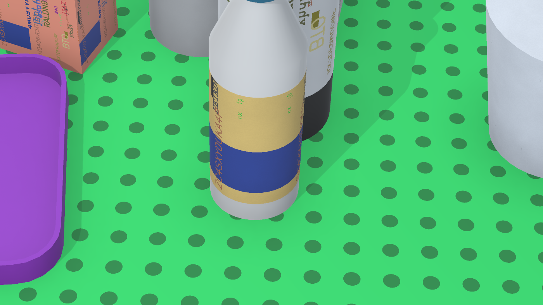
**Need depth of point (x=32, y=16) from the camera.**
872 millimeters.

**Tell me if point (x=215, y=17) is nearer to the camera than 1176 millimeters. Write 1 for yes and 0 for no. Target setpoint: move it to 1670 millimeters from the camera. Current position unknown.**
1.

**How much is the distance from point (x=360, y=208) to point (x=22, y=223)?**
211 millimeters.

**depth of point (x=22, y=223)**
793 millimeters.

